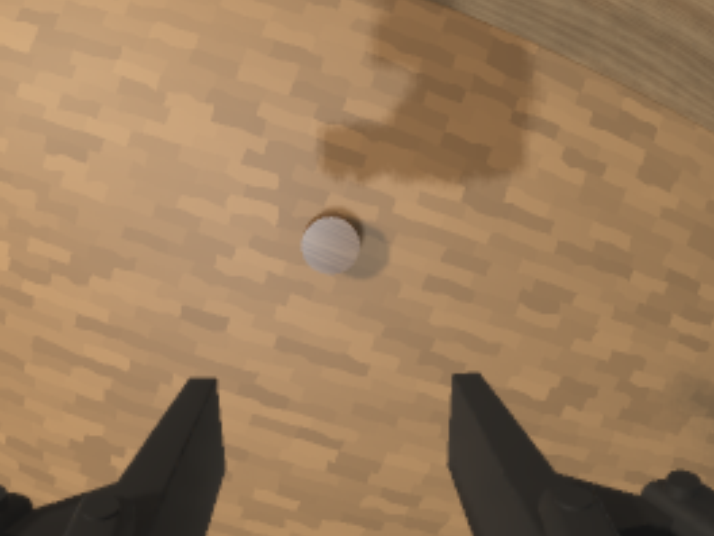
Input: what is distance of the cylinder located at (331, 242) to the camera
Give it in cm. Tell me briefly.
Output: Measured from the camera, the cylinder located at (331, 242) is 36.6 cm away.
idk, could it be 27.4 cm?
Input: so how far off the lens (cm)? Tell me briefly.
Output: Relative to the camera, the cylinder located at (331, 242) sits at a depth of 36.6 cm.
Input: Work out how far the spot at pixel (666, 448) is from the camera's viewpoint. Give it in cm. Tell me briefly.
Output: The depth of the spot at pixel (666, 448) is 44.6 cm.
